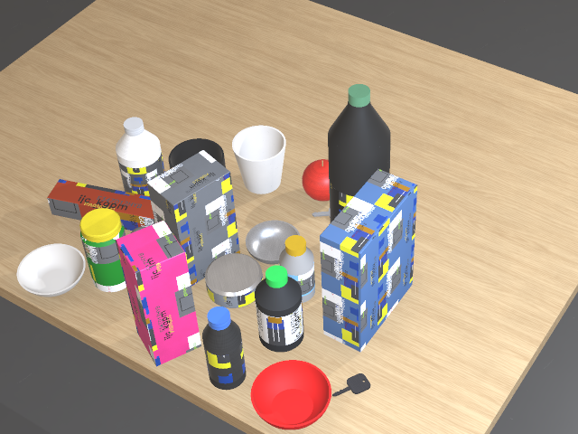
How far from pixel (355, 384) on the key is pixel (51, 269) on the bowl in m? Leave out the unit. 0.51
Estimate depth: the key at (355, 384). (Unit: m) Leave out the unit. 1.48
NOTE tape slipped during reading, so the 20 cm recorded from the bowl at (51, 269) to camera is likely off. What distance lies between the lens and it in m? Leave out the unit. 1.65
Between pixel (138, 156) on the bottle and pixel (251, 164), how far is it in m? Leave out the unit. 0.18
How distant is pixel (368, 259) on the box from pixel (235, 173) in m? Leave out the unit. 0.45
